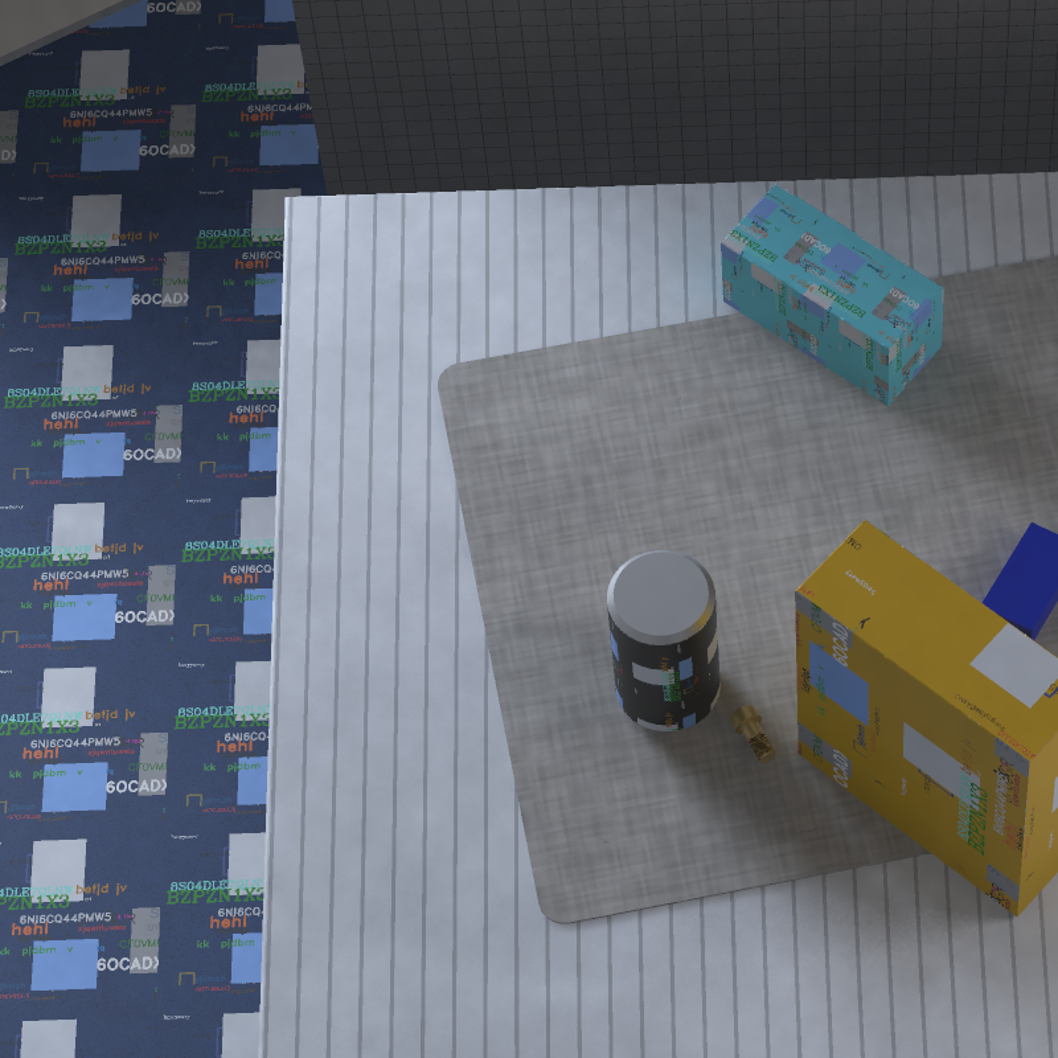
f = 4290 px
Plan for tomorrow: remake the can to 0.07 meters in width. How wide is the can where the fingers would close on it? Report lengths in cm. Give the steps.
Distance from the camera: about 261.4 cm
Edge pixels: (611, 645), (717, 637)
Apparent size = sqrt((717 - 611)^2 + (645 - 637)^2) = 106 px
True size = distance from the camera * apparent size / focal length = 261.4 * 106 / 4290 = 6.5 cm
